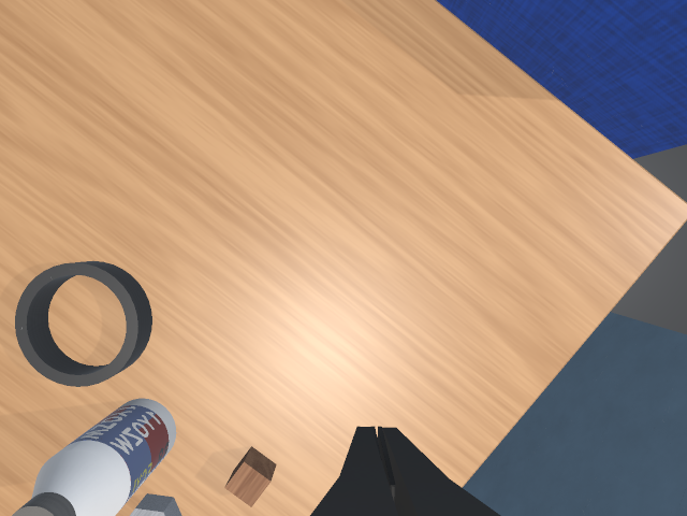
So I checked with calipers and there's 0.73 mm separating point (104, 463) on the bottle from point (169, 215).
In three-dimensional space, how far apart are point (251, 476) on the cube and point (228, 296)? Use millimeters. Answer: Around 138 mm, point to point.
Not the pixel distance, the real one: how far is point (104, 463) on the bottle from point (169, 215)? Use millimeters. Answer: That 0.73 mm doesn't fit this picture. I'd estimate 179 mm.
